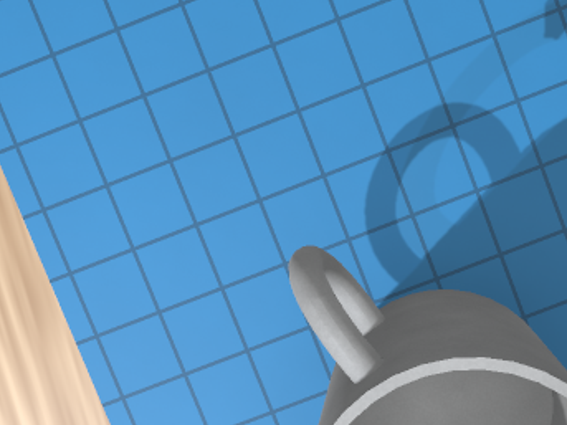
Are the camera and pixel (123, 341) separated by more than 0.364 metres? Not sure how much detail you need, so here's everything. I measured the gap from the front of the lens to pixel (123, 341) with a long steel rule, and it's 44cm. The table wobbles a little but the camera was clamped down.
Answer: Yes.
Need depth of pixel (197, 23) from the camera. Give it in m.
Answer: The camera is 0.426 metres from pixel (197, 23).
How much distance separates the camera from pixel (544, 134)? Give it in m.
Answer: The depth is 0.41 metres.
